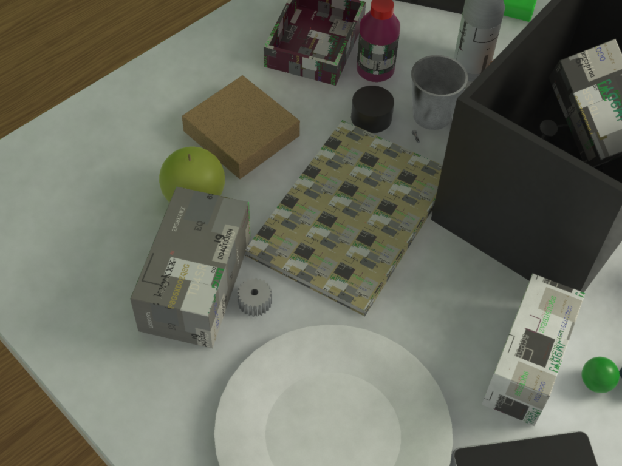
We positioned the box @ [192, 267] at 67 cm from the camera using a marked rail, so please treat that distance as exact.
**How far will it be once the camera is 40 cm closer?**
27 cm

